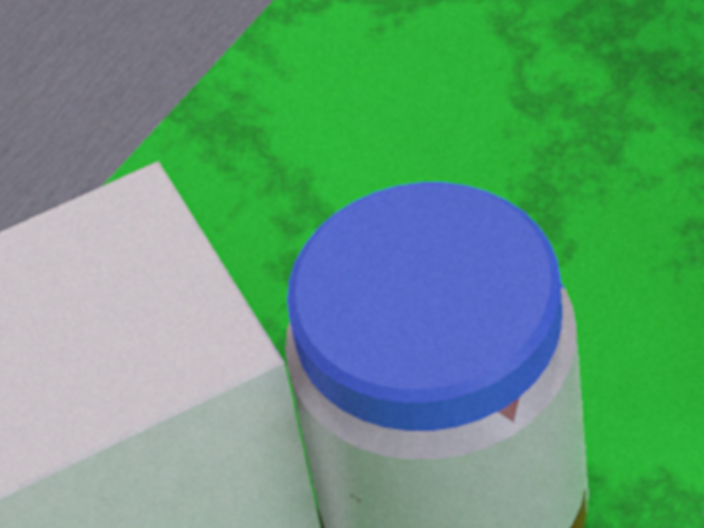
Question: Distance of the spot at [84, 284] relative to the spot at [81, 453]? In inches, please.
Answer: 1.7 inches

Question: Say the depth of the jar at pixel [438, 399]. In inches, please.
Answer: 23.2 inches

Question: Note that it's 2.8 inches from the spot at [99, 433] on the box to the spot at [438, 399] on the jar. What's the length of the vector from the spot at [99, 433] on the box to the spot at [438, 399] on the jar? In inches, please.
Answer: 2.8 inches

